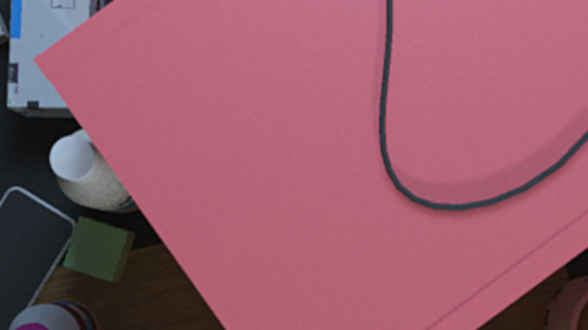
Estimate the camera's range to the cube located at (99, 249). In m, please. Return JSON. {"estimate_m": 1.138}
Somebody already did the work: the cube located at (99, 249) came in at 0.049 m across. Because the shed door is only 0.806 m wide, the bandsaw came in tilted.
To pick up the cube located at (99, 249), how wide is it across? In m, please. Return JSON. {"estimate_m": 0.049}
